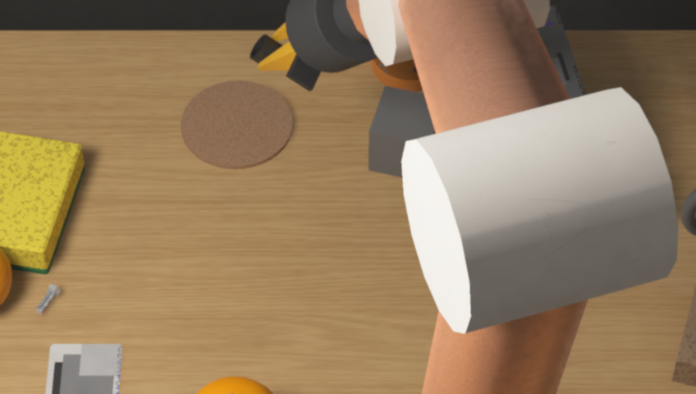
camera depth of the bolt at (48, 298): 164.4 centimetres
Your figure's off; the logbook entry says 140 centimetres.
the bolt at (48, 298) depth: 140 centimetres
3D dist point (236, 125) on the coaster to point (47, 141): 13.2 centimetres
